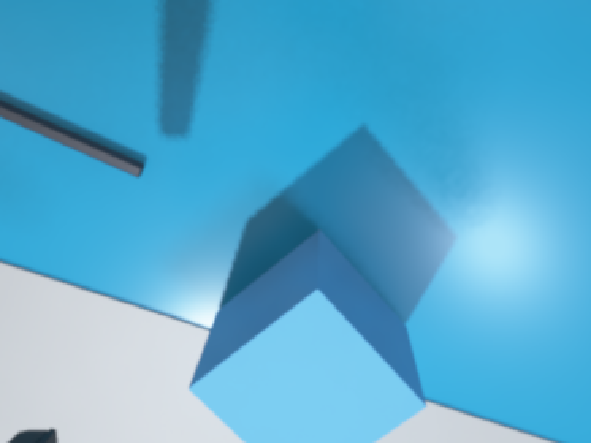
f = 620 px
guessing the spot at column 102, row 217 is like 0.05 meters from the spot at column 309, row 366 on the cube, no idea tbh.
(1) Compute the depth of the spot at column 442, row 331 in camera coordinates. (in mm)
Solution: 172 millimeters
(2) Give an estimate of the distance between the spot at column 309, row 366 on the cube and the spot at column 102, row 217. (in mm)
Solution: 71 millimeters
